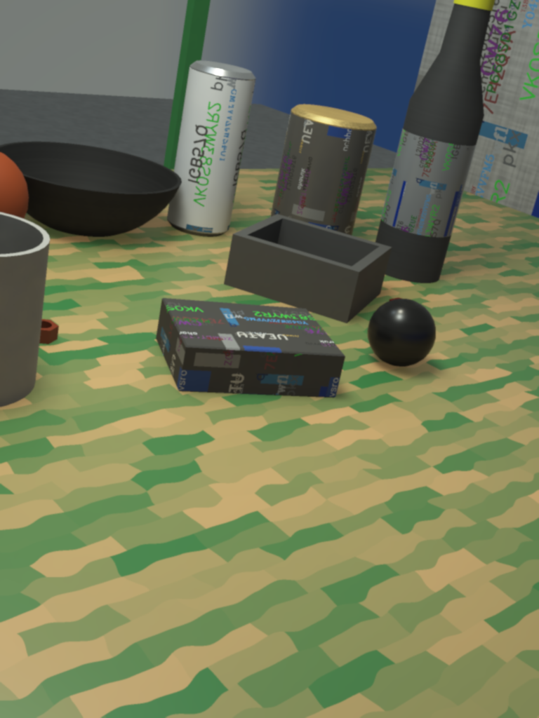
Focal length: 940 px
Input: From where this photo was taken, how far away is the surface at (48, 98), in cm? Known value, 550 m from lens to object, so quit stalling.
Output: It looks closer to 546.9cm, so I'd double-check that 550 m.
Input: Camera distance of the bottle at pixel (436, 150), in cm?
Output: The camera is 73.2cm from the bottle at pixel (436, 150).
